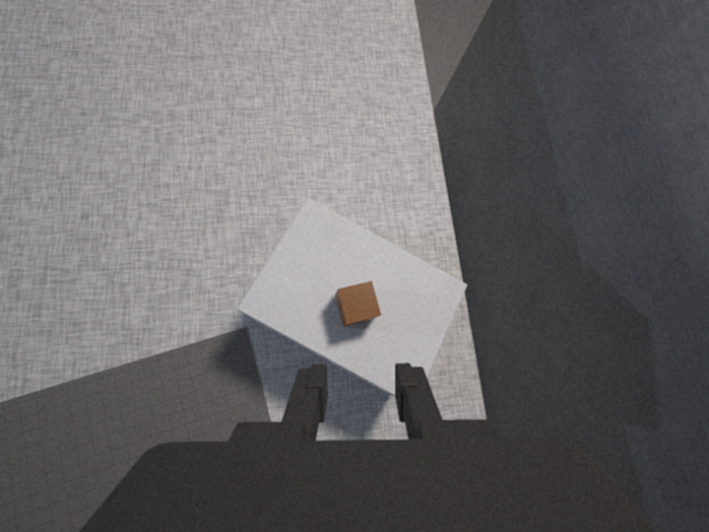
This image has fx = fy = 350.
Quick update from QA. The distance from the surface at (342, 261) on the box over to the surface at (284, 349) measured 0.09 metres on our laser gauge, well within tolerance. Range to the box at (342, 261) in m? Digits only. 0.22
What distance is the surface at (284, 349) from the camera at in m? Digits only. 0.26
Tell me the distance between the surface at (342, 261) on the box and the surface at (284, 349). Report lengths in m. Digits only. 0.09
